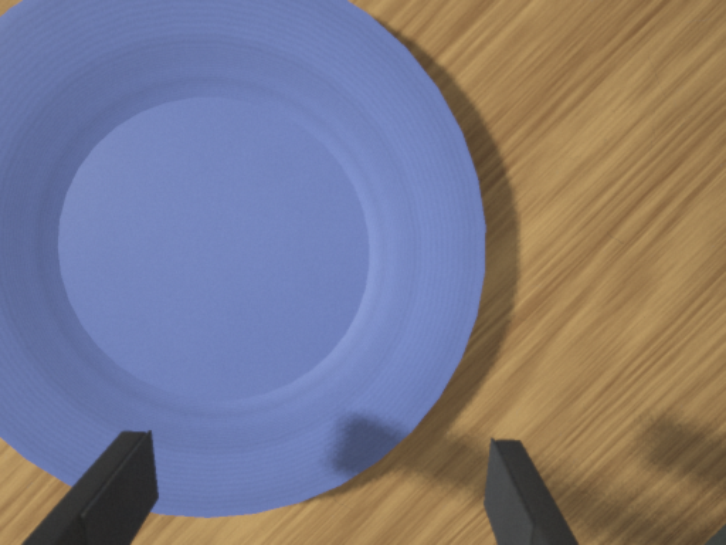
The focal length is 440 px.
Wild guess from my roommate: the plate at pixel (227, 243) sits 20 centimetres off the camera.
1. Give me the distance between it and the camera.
17.4 centimetres
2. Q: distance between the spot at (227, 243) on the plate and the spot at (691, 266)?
20.4 centimetres
